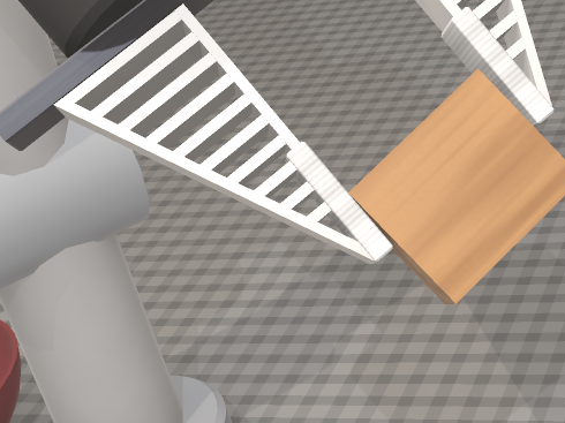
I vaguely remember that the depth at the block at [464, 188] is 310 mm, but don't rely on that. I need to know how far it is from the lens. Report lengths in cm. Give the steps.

Real size ≈ 4.0 cm
Edge pixels: (397, 253), (531, 124)
Size in pixels = √((531 − 397)² + (253 − 124)²) = 186 px
Focal length ≈ 1370 px
Distance from the camera = focal length × real size / size in pixels = 1370 × 4.0 / 186 = 29.5 cm
